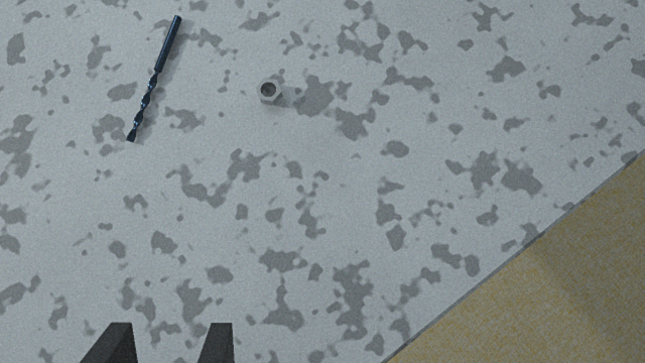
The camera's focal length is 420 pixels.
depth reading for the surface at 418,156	6.9 in
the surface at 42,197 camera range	6.9 in
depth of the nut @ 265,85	7 in
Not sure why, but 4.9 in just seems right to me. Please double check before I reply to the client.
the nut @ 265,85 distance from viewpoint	7 in
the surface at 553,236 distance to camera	36.8 in
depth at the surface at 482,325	35.7 in
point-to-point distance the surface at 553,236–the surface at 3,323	39.5 in
